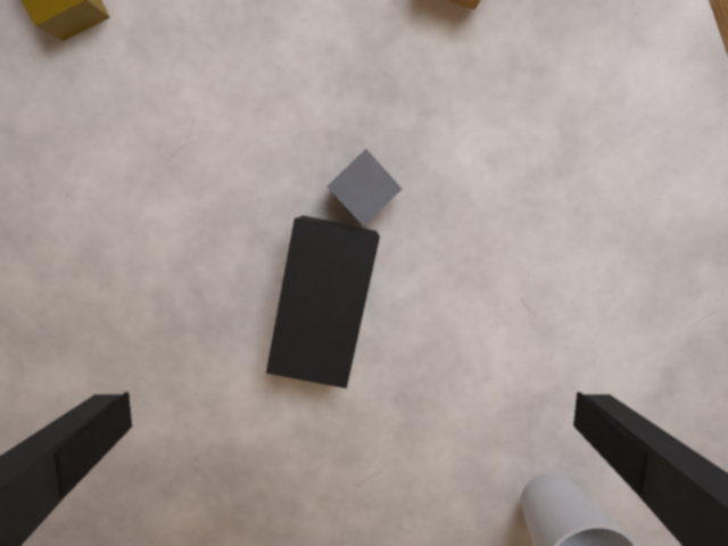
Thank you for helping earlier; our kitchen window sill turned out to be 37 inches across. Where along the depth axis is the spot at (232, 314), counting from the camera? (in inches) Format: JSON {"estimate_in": 14}
